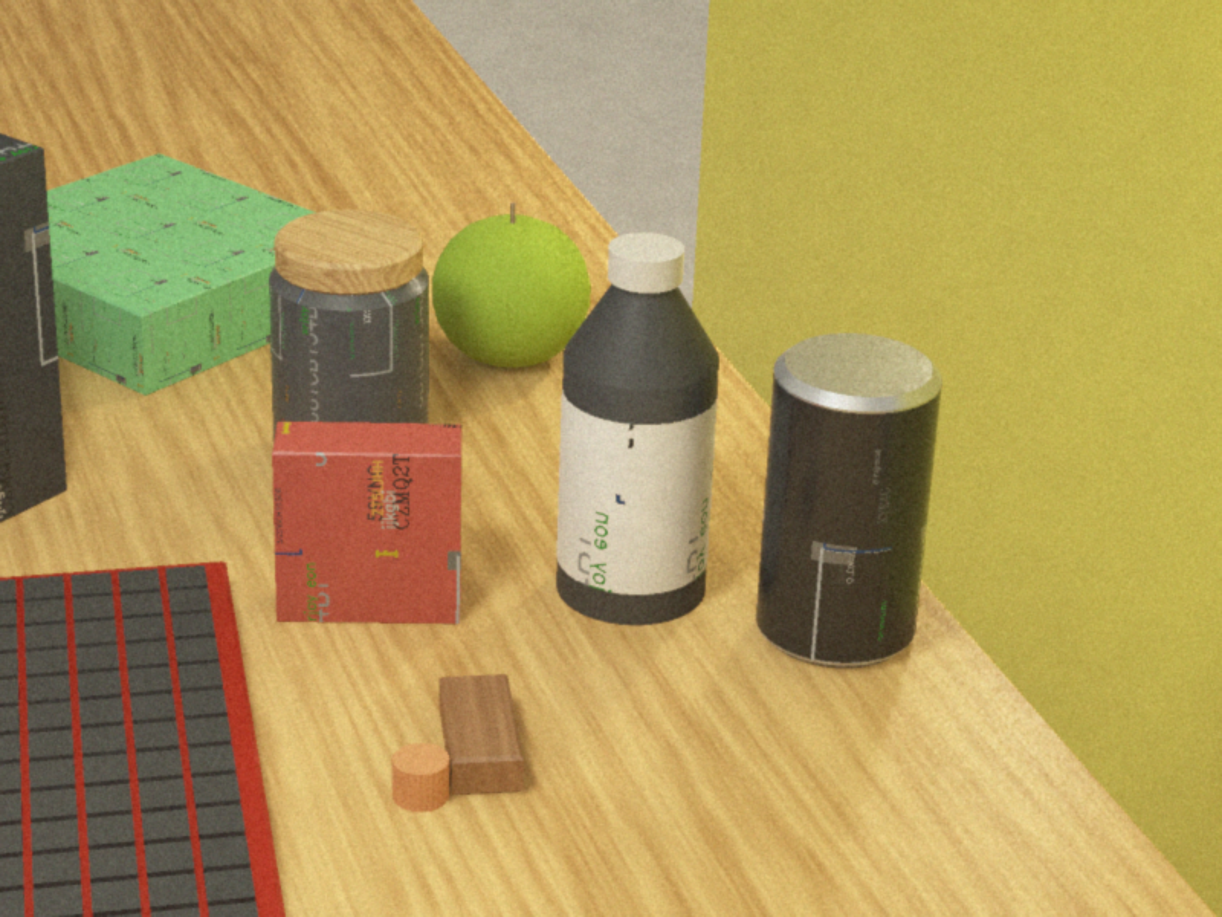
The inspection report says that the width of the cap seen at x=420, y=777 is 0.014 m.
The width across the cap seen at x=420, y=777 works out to 0.014 m.
